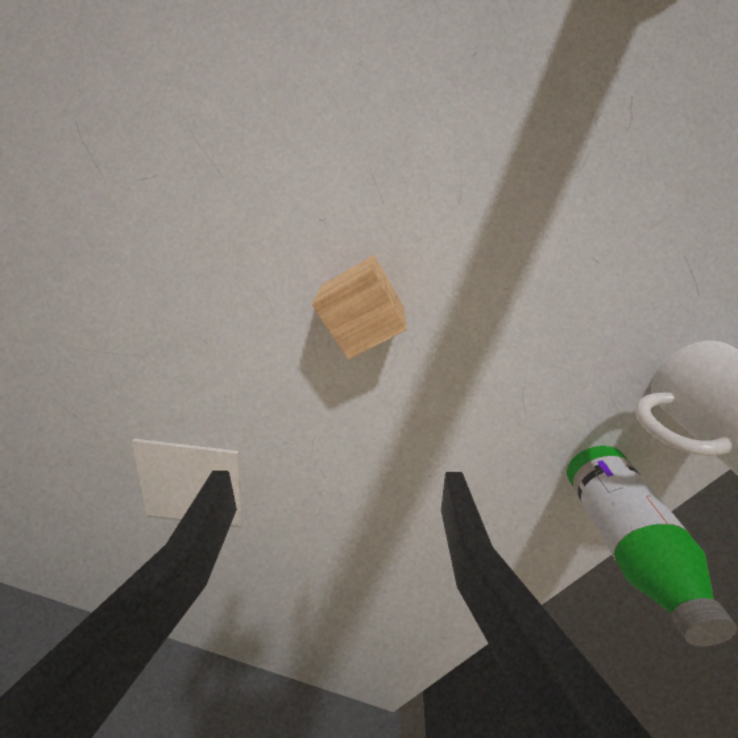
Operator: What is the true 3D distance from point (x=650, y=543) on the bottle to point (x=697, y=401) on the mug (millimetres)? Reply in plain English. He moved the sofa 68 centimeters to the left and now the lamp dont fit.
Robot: I get 109 mm.
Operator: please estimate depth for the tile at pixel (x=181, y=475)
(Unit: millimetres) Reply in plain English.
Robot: Around 397 mm.
